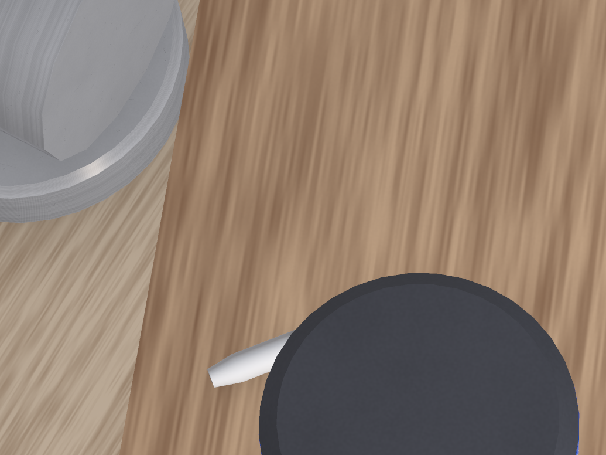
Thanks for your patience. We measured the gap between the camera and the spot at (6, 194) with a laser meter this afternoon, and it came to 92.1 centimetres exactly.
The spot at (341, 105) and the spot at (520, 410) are 13.1 centimetres apart.
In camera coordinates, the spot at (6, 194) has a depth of 92.1 centimetres.
